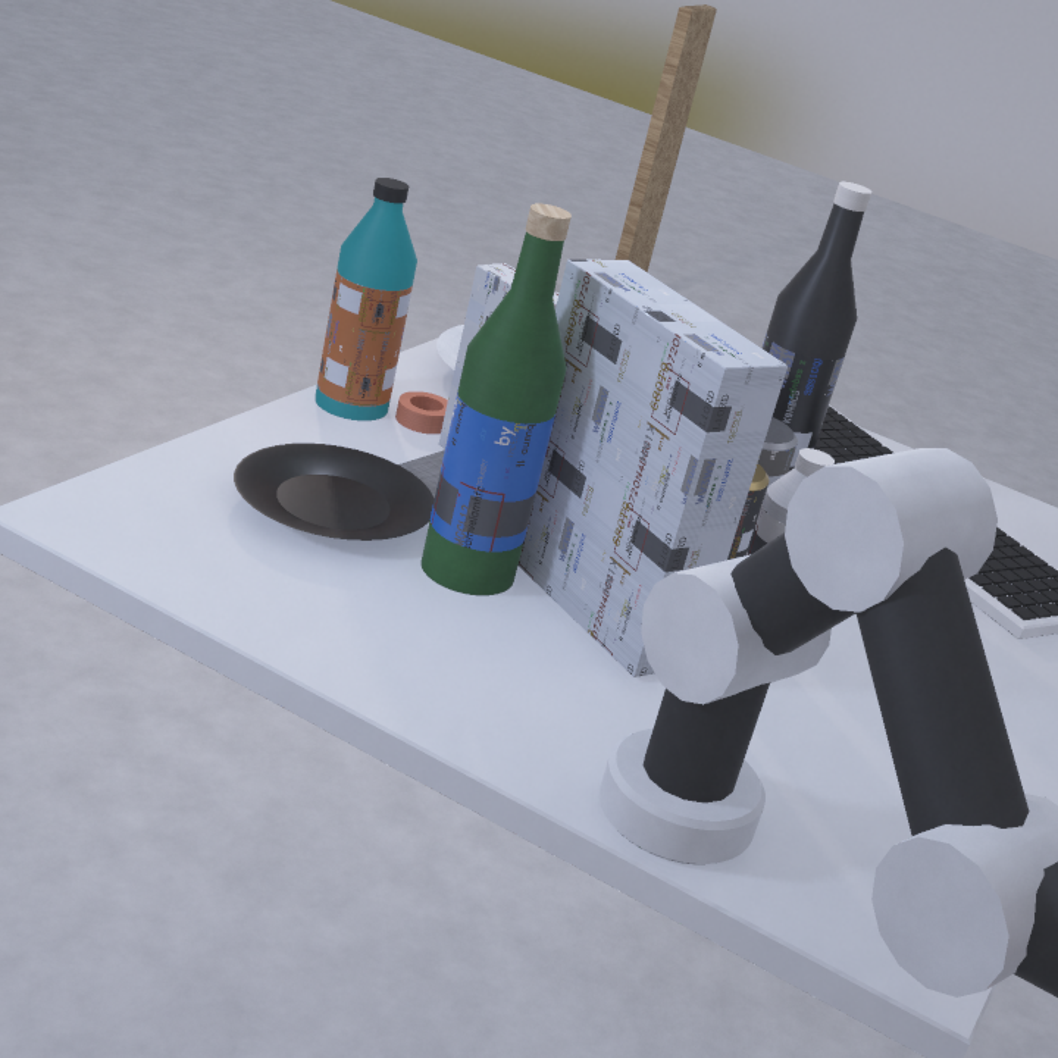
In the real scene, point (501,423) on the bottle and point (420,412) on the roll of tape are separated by 317mm, point to point.
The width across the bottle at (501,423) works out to 73mm.
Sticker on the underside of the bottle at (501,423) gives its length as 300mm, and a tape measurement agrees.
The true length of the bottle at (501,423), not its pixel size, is 300mm.
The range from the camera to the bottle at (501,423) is 1161mm.
